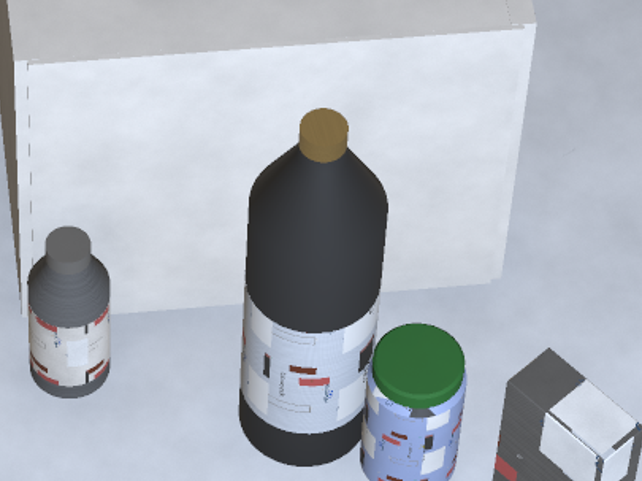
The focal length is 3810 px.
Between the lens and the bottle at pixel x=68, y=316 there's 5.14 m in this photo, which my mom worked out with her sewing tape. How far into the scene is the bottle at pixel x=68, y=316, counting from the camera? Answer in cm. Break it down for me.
Depth = 514.0 cm (from the question)
There's nothing to calculate: the depth is 514.0 cm.
